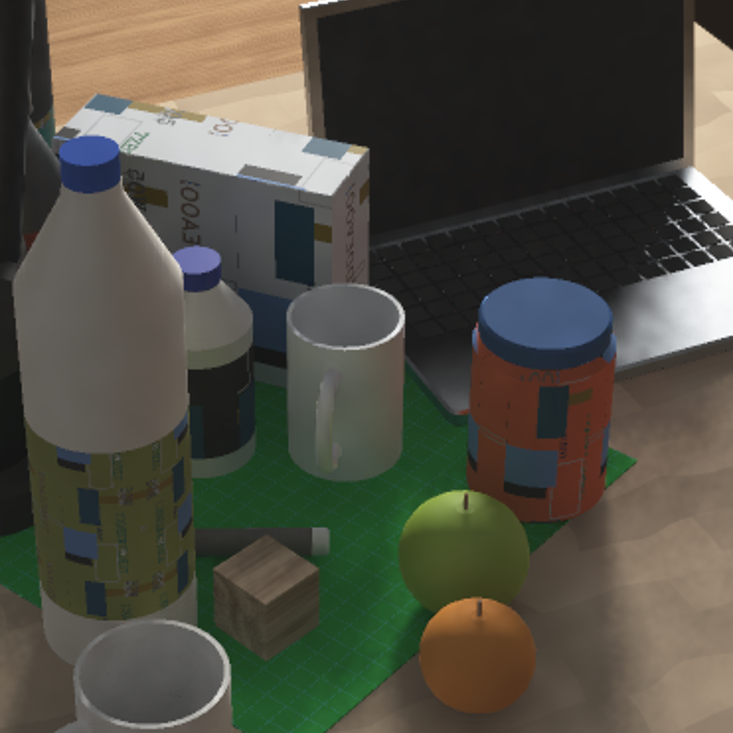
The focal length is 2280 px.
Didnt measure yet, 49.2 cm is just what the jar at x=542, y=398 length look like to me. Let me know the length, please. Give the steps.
Distance from the camera ≈ 134.9 cm
Edges: (536, 523), (546, 280)
Size in pixels = √((546 - 536)² + (523 - 280)²) = 243 px
Physical size = distance from the camera × size in pixels / focal length = 134.9 × 243 / 2280 = 14.4 cm
